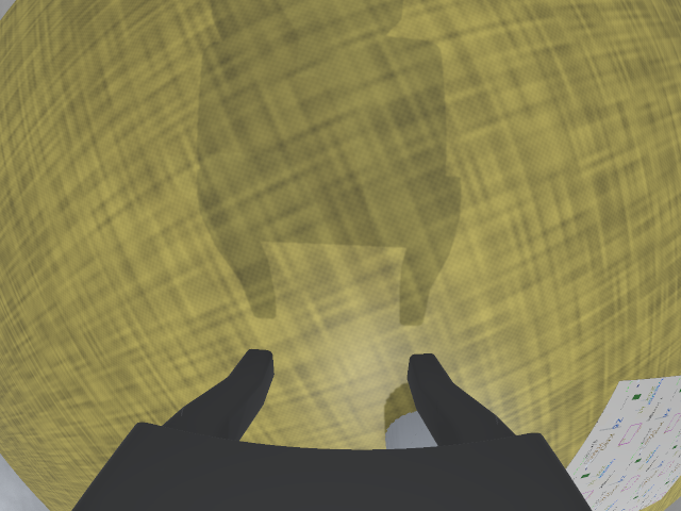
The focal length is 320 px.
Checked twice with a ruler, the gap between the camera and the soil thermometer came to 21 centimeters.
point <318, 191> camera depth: 12 centimeters.
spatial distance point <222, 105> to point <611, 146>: 17 centimeters.
